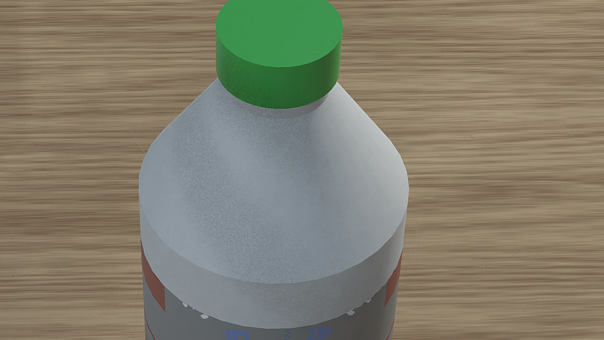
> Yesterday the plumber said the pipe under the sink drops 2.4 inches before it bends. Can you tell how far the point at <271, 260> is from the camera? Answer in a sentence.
I'd say 15.7 inches.
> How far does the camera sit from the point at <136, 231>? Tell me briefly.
Looks like 22.7 inches.
